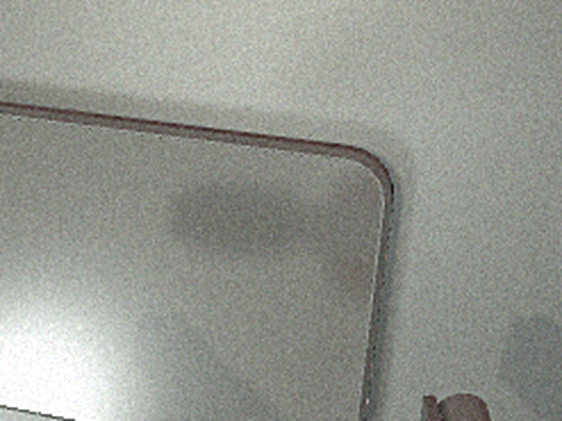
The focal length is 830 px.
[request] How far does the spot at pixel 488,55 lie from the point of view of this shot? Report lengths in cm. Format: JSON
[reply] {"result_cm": 16.3}
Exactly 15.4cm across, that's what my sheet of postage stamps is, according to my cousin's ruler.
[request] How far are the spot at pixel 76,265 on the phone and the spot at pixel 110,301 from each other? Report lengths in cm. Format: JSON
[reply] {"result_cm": 1.1}
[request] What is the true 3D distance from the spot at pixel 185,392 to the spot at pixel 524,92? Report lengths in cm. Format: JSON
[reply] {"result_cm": 9.6}
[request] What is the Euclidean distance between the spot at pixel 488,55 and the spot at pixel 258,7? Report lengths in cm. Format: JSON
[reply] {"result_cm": 4.7}
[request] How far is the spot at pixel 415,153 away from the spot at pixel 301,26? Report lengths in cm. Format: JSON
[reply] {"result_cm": 3.5}
